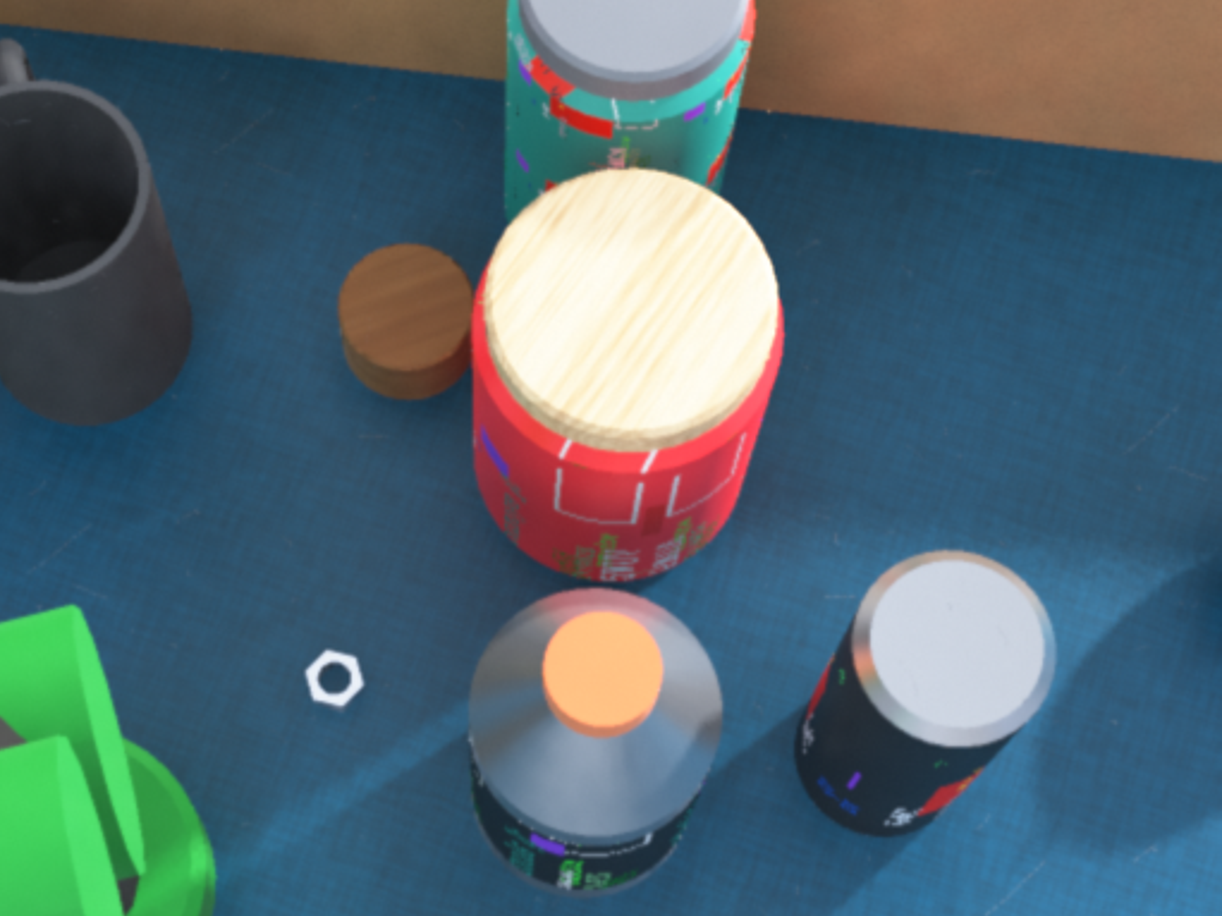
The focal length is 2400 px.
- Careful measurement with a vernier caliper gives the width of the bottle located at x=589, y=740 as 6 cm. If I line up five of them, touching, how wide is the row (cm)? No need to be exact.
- 30 cm.
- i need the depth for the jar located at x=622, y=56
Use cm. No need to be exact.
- 59 cm.
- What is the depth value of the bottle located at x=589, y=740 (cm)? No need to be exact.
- 56 cm.
